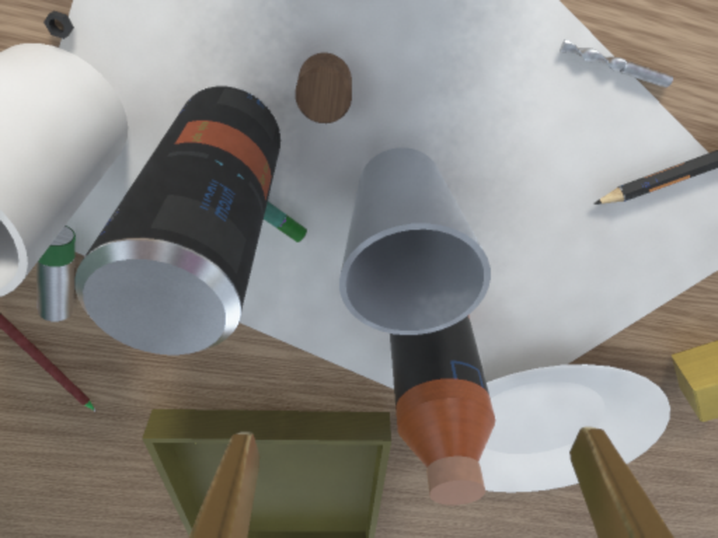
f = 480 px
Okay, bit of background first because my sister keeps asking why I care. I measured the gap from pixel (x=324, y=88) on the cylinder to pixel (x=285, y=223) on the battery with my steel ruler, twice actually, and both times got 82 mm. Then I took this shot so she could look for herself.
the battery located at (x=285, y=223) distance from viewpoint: 257 mm.
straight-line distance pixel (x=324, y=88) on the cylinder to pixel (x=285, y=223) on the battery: 82 mm.
